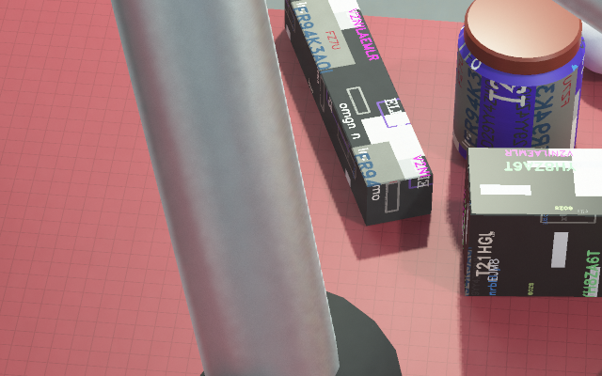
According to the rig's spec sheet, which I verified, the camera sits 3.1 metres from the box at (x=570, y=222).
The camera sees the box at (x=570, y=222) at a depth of 3.1 metres.
